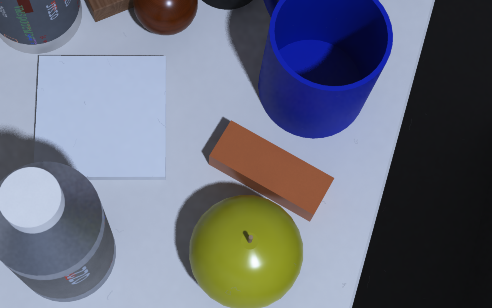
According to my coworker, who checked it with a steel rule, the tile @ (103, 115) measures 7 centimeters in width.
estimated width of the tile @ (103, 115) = 7 centimeters
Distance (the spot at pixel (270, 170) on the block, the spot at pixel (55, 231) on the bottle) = 14 centimeters
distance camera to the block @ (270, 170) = 47 centimeters
